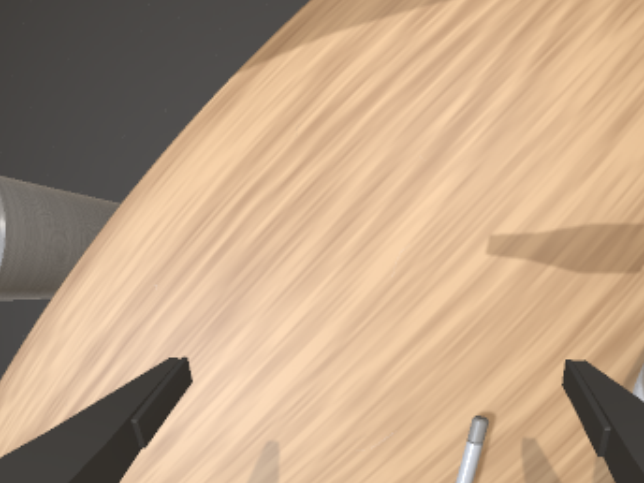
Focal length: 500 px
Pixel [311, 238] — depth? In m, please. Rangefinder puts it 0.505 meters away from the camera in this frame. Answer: 0.505
